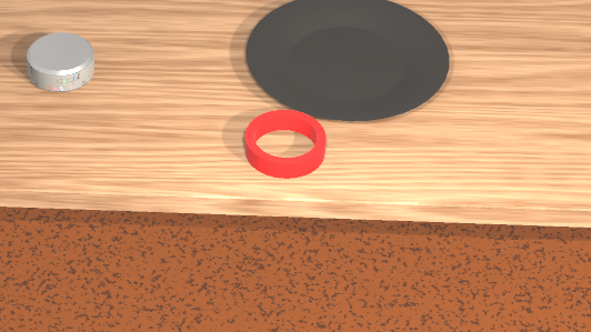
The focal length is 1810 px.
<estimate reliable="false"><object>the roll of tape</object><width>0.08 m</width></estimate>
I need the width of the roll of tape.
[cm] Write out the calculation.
Depth ≈ 215.7 cm
Endpoints: (246, 144), (324, 144)
Size in the image = 324 - 246 = 78 px
Real size = depth * size in the image / focal length = 215.7 * 78 / 1810 = 9.3 cm
